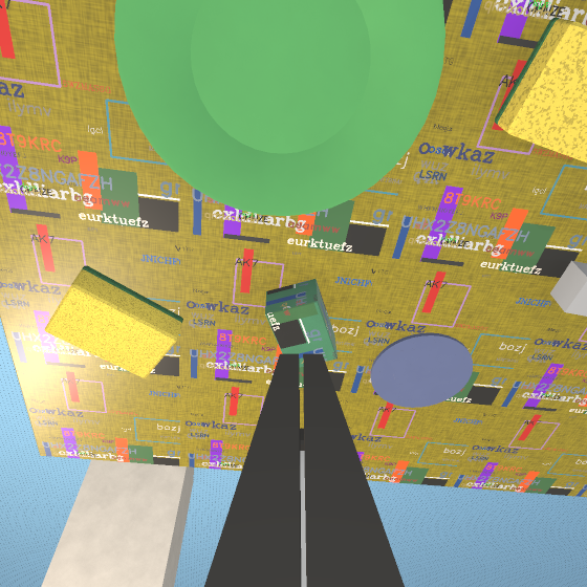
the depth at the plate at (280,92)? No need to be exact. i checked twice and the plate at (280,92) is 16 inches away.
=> 16 inches.
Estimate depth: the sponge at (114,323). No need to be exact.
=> 20 inches.
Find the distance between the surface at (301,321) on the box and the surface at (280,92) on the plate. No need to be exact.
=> 9 inches.
